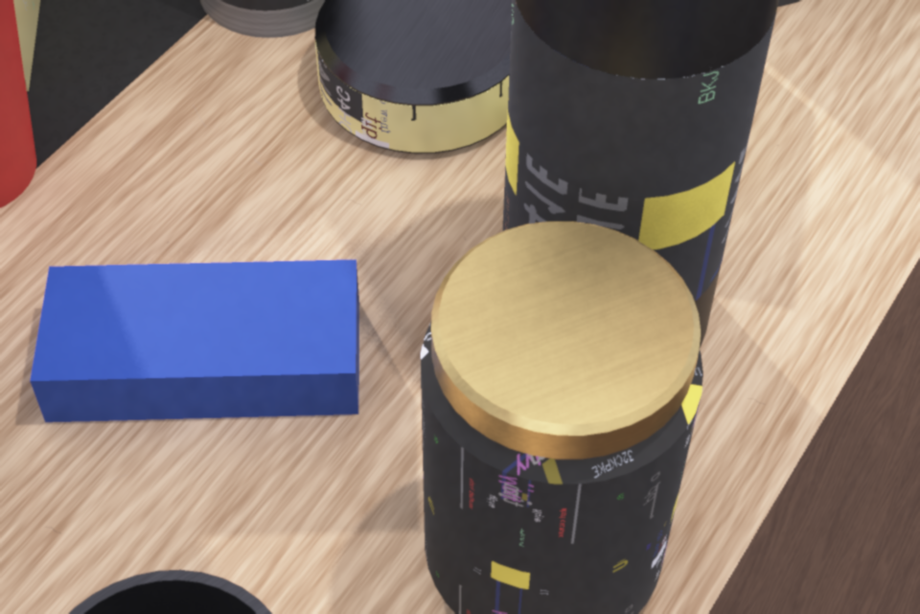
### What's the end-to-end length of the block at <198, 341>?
Approx. 10.9 cm

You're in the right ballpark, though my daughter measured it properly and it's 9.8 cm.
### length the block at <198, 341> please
9.8 cm

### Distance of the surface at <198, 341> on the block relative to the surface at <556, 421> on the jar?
Approx. 16.1 cm

